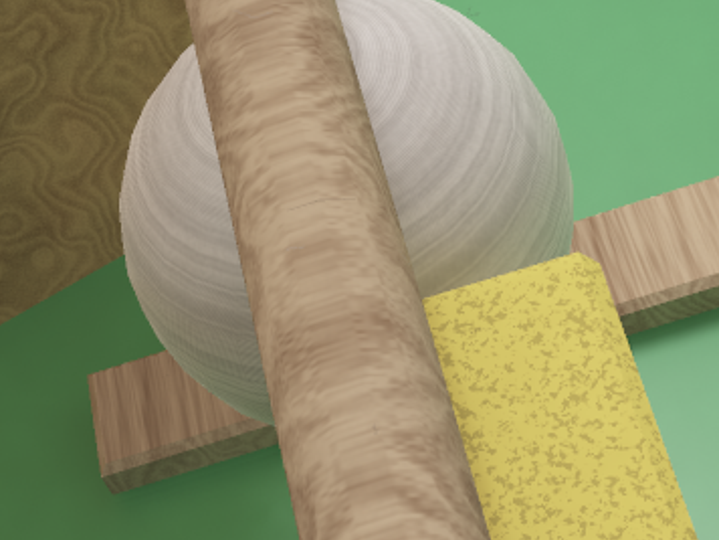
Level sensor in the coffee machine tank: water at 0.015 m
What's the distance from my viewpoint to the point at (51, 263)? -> 0.48 m.
